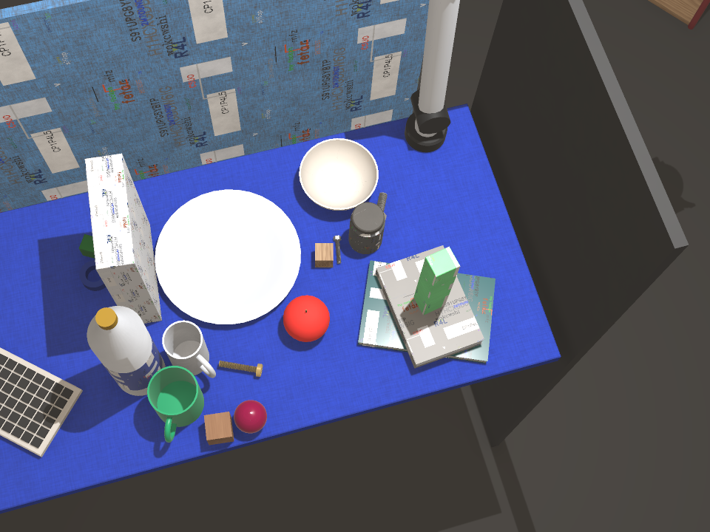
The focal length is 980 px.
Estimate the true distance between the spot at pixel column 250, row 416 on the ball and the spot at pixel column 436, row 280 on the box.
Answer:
39 cm
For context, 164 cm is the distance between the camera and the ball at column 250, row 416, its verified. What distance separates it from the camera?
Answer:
164 cm
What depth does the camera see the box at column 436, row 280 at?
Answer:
157 cm
